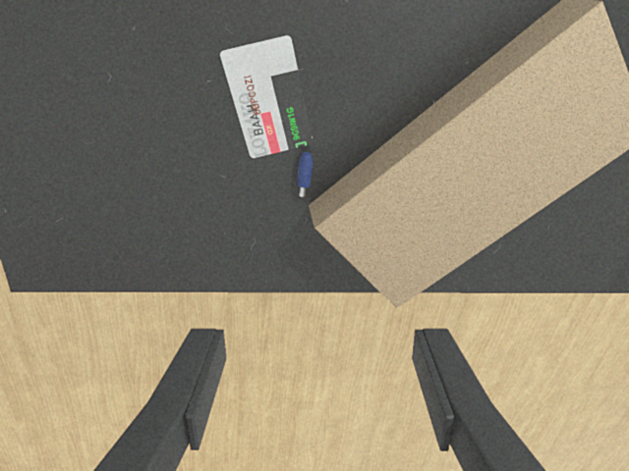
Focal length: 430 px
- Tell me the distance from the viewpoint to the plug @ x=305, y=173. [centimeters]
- 36.6 centimetres
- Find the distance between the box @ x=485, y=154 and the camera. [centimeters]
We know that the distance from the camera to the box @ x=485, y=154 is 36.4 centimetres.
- 36.4 centimetres
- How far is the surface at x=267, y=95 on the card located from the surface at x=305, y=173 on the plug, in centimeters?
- 7.3 centimetres
